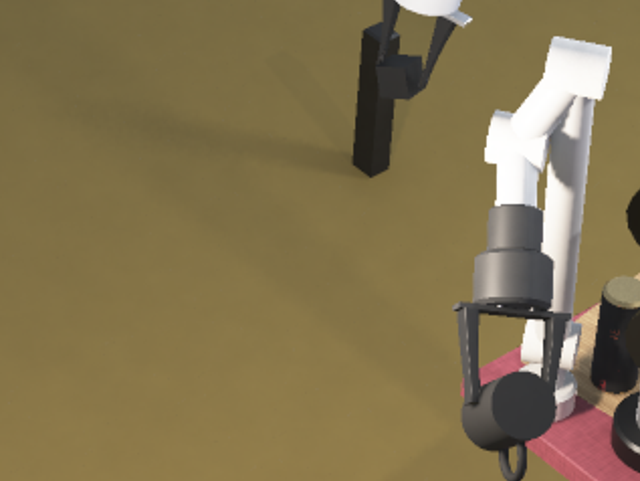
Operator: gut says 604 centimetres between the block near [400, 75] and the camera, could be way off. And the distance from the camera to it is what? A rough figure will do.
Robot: ~365 centimetres
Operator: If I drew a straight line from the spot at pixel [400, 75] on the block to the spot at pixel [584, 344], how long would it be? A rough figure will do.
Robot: ~37 centimetres
